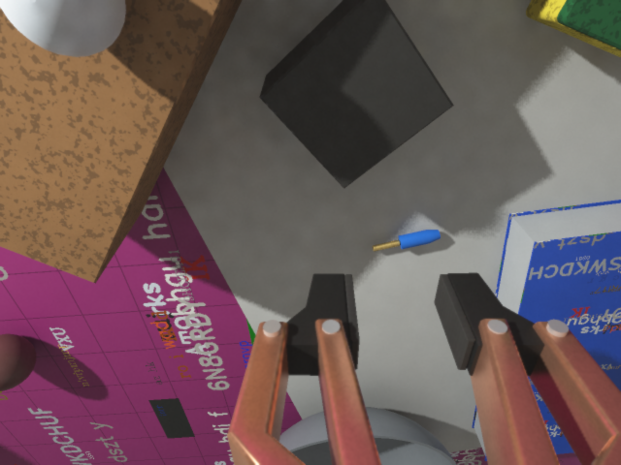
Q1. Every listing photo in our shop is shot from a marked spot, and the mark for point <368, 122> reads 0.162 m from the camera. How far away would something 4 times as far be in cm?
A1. 64.8 cm

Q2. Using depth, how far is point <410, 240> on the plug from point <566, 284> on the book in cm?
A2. 9.4 cm

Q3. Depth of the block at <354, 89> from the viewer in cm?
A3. 15.4 cm

